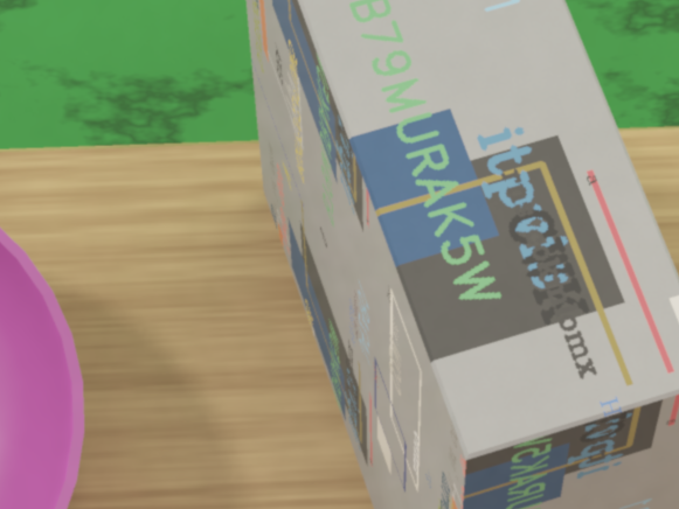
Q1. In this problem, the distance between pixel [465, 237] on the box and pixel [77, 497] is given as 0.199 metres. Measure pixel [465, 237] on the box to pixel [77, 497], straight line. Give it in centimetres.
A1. 19.9

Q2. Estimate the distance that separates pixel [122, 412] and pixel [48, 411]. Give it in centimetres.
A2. 2.8

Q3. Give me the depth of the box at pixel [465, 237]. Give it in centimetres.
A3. 52.3

